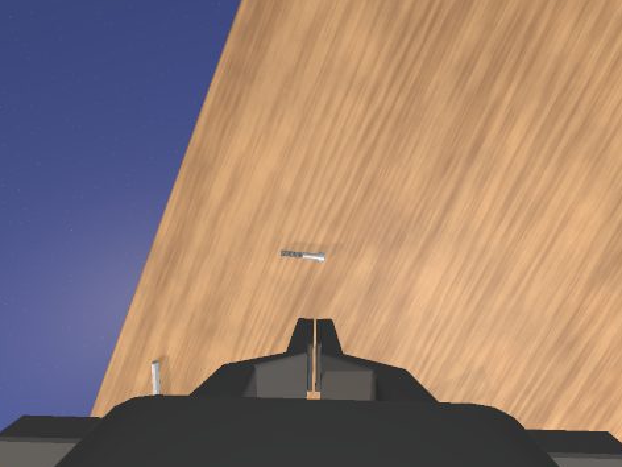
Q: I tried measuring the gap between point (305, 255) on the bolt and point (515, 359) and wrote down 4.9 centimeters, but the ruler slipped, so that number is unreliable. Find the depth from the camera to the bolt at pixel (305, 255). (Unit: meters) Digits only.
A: 0.245
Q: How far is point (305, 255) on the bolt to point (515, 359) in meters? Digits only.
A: 0.229
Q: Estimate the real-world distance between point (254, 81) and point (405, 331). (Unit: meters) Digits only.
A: 0.268
